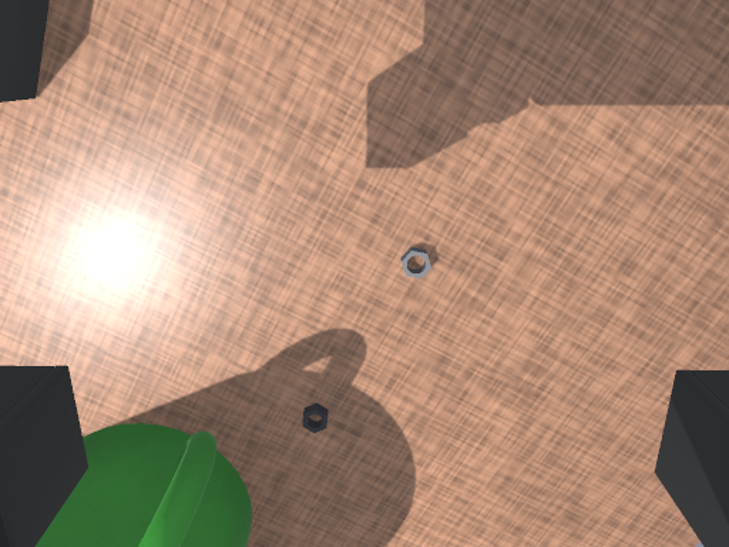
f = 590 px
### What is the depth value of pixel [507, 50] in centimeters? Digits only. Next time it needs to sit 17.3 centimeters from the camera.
19.1

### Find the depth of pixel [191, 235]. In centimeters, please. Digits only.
21.3

